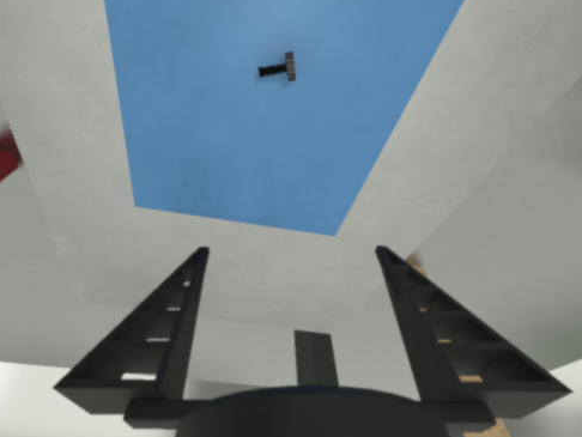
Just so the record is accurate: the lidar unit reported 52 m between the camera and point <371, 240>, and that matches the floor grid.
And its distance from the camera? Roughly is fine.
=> About 52cm, going by the photo. Is 52 m a typo?
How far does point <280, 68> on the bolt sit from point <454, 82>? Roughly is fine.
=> Approximately 21cm.
